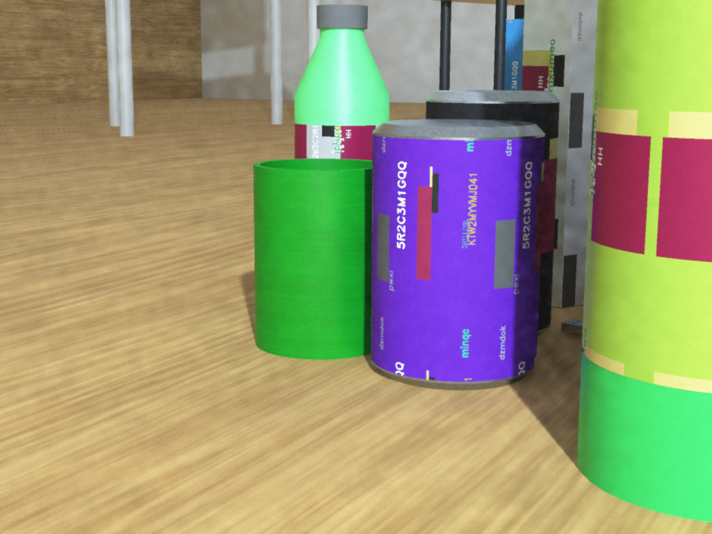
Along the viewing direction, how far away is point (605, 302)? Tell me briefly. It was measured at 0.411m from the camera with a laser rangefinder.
Depth: 0.411m.
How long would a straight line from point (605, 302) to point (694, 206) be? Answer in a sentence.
It comes to 0.055m.
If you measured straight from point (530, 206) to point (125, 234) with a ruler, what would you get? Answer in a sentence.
It comes to 0.607m.
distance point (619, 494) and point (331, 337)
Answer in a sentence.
I get 0.232m.
